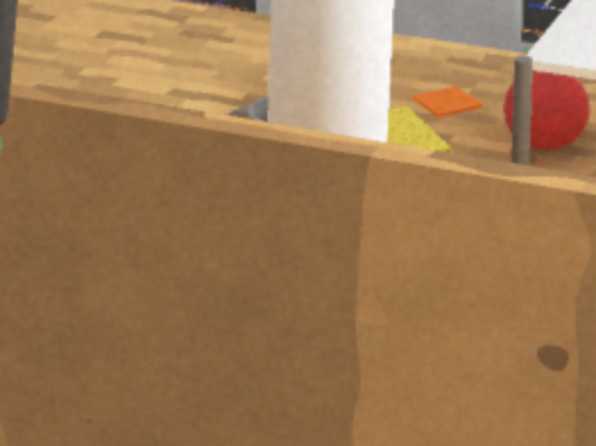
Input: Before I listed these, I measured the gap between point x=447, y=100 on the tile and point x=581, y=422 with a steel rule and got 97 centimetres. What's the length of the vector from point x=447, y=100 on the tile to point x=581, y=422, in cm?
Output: 97 centimetres
